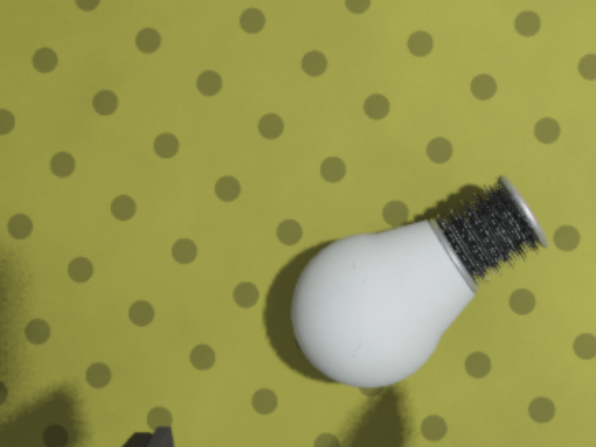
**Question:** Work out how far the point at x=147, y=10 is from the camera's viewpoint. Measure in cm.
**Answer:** 26 centimeters from the camera.

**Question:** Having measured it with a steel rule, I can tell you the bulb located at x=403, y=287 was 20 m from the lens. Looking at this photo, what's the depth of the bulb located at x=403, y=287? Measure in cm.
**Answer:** Roughly 20 centimeters. The 20 m figure must have the wrong number or unit.

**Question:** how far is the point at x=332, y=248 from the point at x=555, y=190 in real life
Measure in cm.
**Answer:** About 8 centimeters, straight-line.

